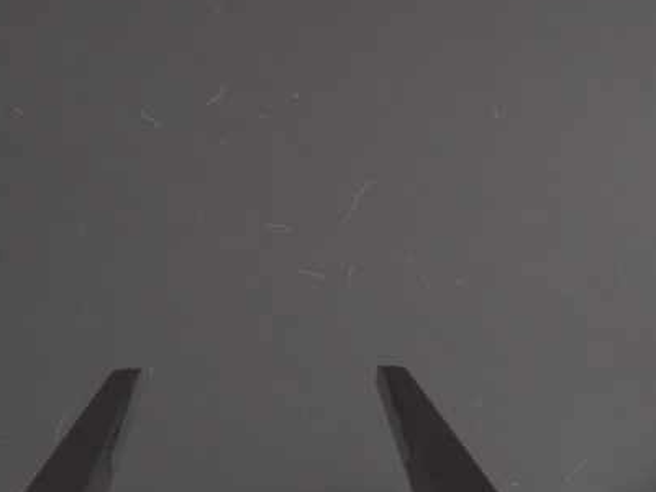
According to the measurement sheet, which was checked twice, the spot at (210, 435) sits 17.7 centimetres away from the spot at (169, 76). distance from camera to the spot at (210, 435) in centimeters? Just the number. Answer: 26
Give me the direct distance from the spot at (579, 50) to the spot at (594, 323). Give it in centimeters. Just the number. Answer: 12.1
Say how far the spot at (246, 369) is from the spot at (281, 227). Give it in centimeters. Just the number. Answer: 7.6
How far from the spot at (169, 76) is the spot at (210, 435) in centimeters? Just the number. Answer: 17.7
